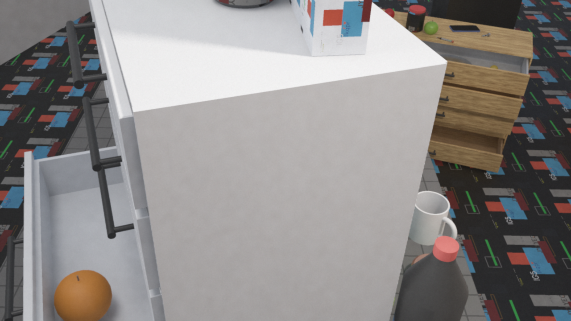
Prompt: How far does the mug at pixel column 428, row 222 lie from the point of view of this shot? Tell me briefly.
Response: 110.7 centimeters from the camera.

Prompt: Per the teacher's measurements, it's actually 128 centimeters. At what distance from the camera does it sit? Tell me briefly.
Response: 128 centimeters from the camera.

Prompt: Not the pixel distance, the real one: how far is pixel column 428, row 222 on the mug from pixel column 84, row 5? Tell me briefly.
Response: 443.1 centimeters

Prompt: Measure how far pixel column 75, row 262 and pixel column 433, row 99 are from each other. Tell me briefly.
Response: 74.8 centimeters

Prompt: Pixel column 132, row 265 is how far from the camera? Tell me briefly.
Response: Depth: 105.7 centimeters.

